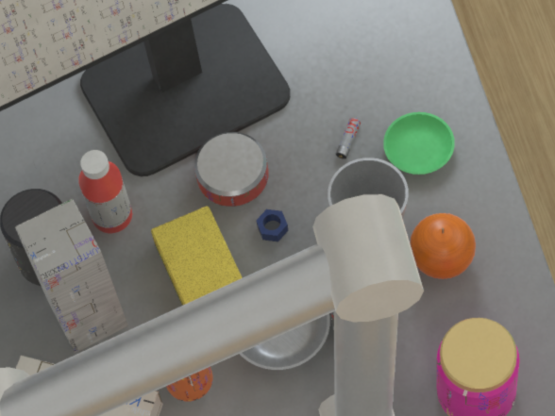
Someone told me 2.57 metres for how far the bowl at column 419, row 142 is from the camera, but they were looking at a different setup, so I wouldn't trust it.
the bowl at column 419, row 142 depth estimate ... 2.2 metres
